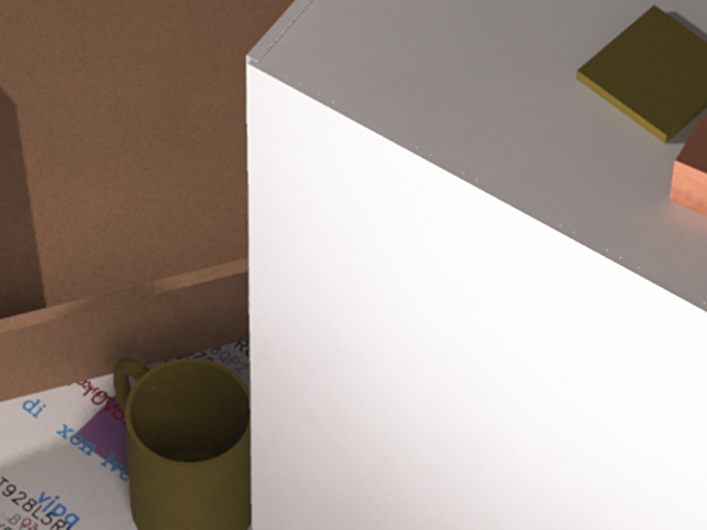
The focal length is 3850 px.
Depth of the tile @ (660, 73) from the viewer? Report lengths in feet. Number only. 5.8
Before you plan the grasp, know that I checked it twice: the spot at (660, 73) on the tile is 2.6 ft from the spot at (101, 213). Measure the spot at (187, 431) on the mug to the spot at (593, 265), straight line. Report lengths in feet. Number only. 2.3
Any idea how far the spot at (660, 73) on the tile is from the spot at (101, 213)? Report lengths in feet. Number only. 2.6
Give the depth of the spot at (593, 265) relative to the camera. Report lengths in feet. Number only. 5.6
